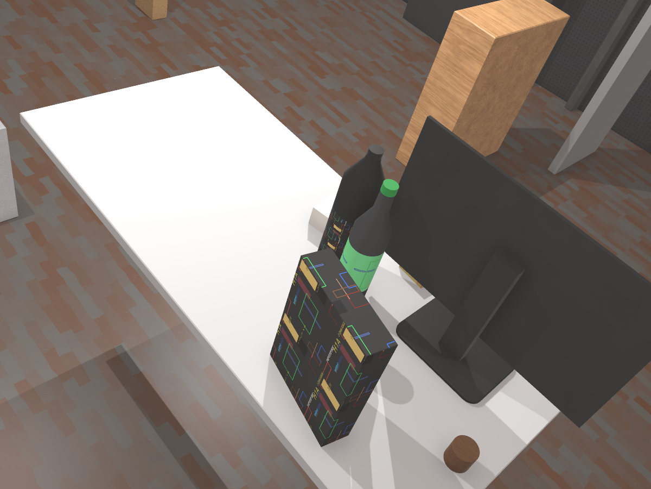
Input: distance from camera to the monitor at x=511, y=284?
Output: 111.4 cm
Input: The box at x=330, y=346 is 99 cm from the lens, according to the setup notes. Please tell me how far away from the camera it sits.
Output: 99 cm
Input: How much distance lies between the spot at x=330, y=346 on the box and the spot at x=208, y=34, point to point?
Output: 283.5 cm
